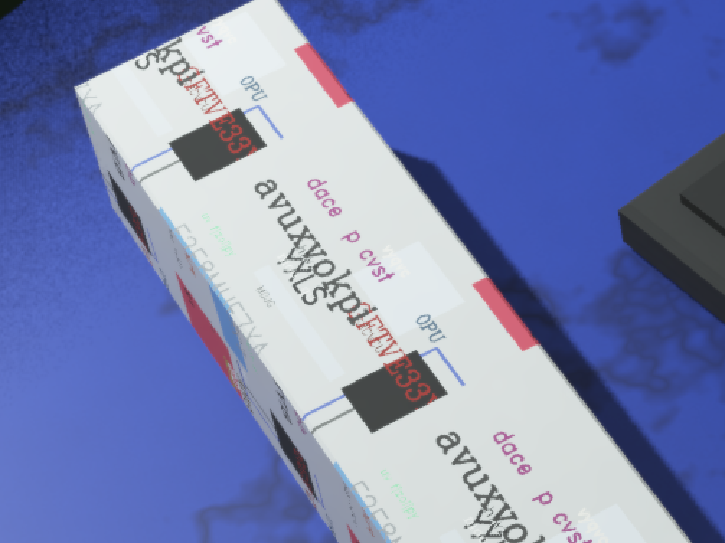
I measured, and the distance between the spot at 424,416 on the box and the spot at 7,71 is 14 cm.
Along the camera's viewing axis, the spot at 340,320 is 55 cm out.
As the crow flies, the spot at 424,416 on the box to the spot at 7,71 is 14 cm.
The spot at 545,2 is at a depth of 64 cm.
